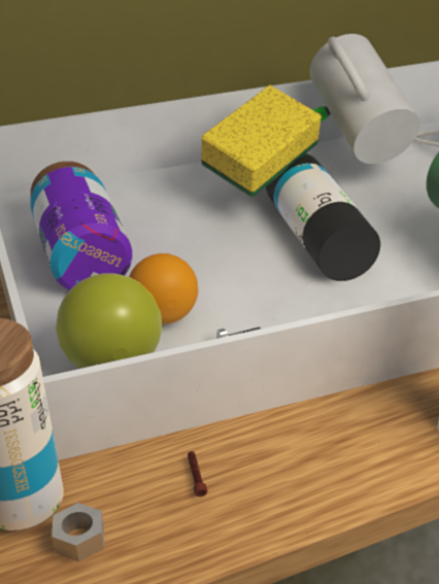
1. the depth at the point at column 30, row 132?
The depth is 100cm.
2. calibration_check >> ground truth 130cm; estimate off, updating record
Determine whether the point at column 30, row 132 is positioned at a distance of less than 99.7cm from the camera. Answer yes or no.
No
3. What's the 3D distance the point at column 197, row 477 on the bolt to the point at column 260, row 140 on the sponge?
Straight line: 46.4cm.
